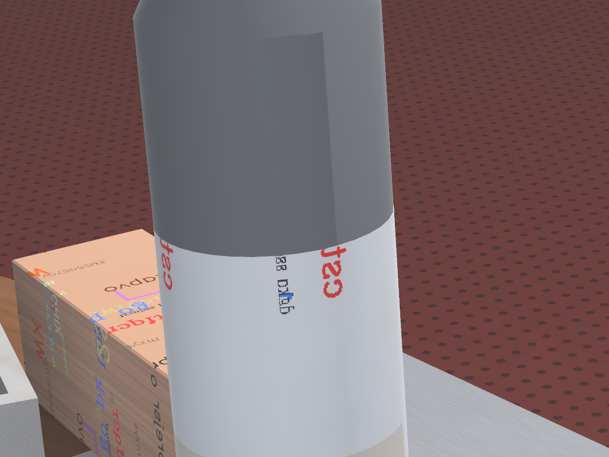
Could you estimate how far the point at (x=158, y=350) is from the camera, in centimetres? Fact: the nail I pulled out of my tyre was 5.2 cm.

about 89 cm

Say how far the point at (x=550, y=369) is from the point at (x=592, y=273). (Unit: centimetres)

about 37.5 cm

